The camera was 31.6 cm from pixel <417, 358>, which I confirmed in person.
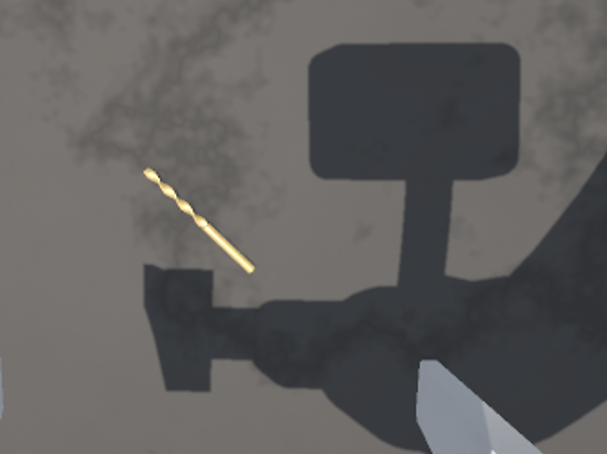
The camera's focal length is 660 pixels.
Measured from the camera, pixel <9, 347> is 30 cm away.
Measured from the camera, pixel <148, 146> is 28.6 cm away.
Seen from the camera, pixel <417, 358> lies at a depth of 31.6 cm.
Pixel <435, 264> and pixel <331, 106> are 8.4 cm apart.
